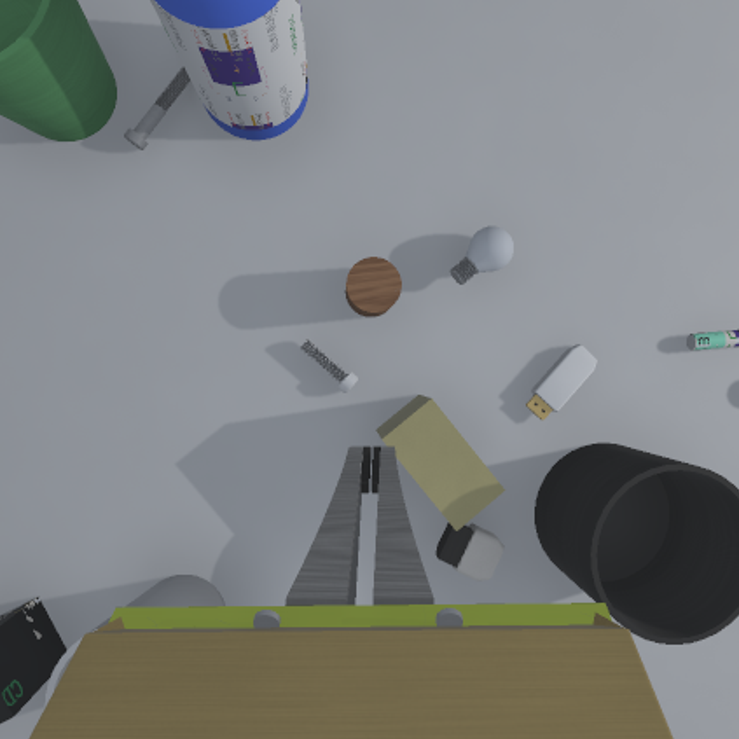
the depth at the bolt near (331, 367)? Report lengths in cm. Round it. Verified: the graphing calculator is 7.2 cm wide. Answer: The bolt near (331, 367) sits about 35 cm away.
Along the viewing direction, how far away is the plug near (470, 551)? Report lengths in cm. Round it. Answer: Its depth is about 35 cm.
